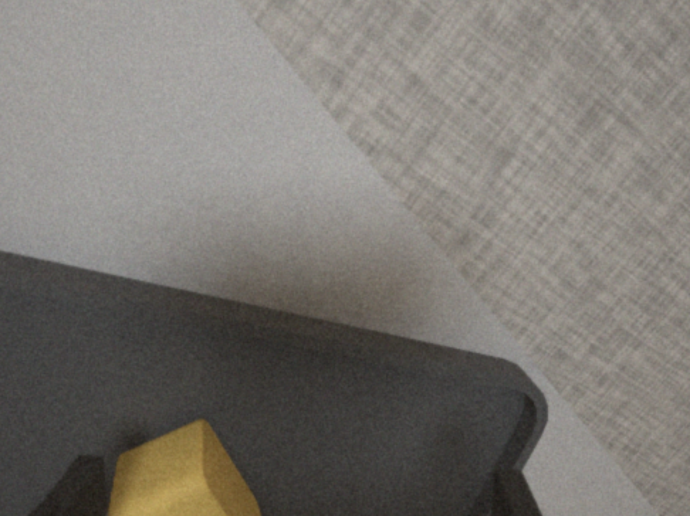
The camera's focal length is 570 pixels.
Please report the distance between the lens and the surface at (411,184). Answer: About 14.6 centimetres
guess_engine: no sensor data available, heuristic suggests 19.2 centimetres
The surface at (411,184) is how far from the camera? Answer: About 14.6 centimetres
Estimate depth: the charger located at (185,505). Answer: About 13.6 centimetres
